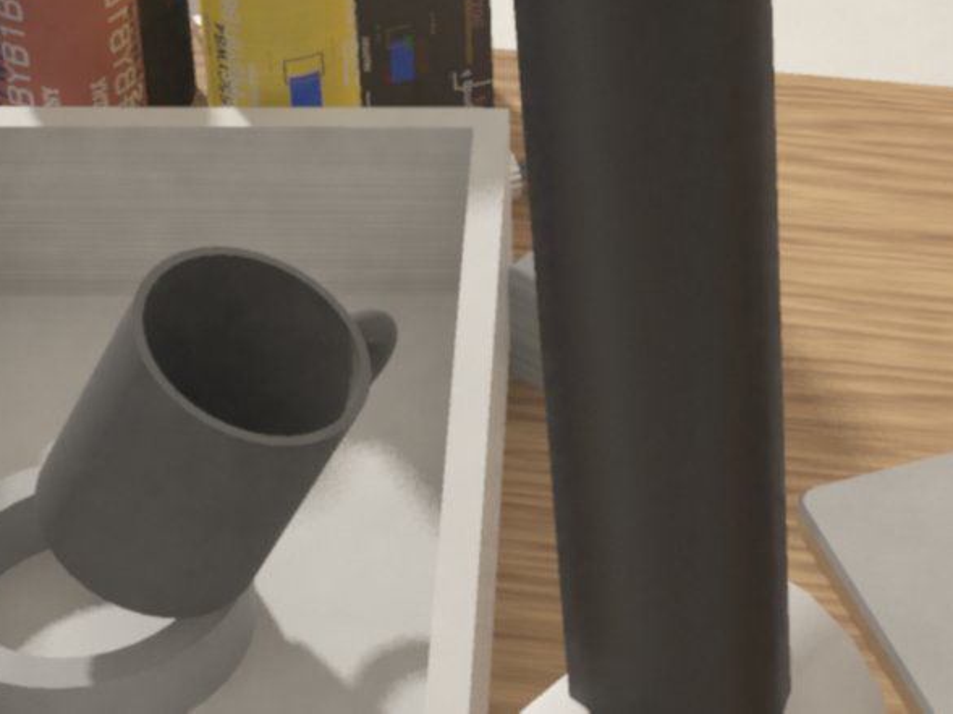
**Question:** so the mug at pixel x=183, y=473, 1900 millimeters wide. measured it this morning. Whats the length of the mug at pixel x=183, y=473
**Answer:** 108 millimeters

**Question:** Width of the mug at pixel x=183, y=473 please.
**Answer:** I think there's been a mix-up: it looks like 69 millimeters, not 1900 millimeters.

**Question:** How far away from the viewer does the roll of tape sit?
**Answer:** 809 millimeters

